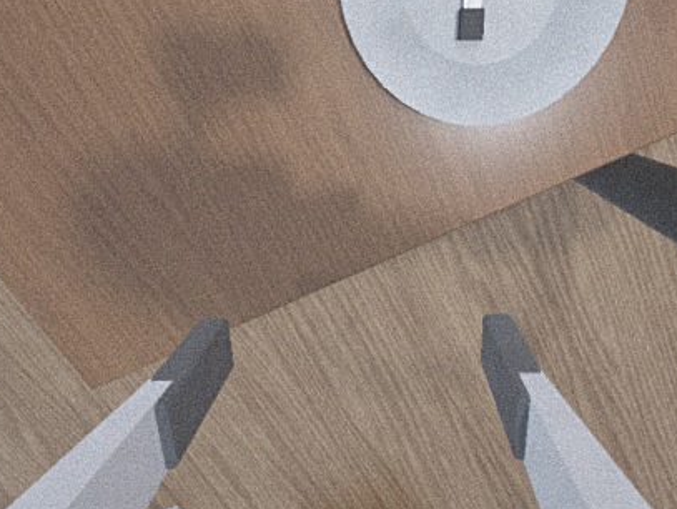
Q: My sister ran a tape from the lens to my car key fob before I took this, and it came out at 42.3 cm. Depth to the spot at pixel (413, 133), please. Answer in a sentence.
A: It's about 35.5 cm away.
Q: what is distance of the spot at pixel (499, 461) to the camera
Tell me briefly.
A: Depth: 141.8 cm.
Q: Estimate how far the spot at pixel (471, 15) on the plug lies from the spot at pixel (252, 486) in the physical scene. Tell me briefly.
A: Just about 160 cm.
